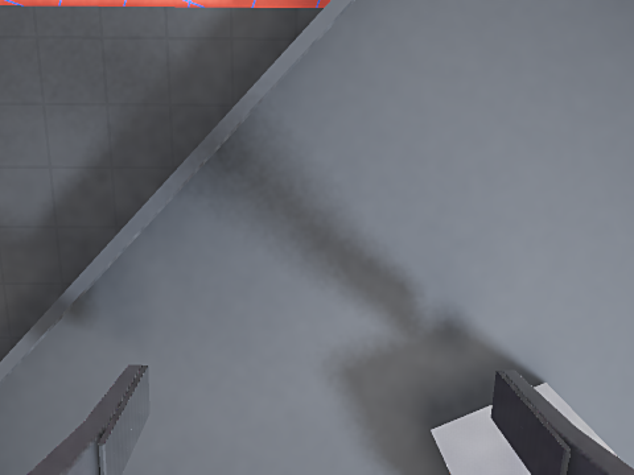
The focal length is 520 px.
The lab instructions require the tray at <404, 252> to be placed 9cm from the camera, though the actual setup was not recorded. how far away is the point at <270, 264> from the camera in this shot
16cm
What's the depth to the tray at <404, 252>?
17cm
